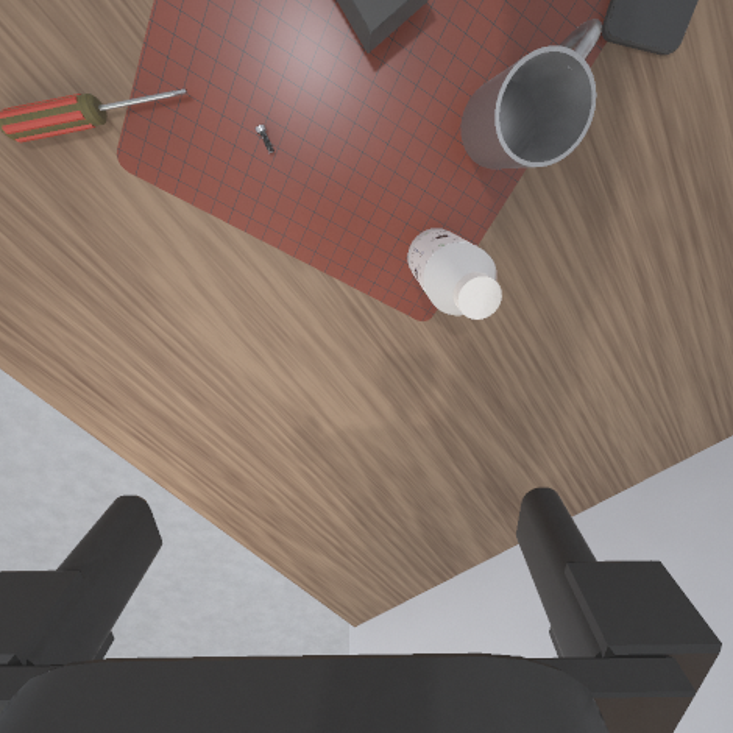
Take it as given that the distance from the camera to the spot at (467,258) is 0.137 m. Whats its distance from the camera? 0.137 m
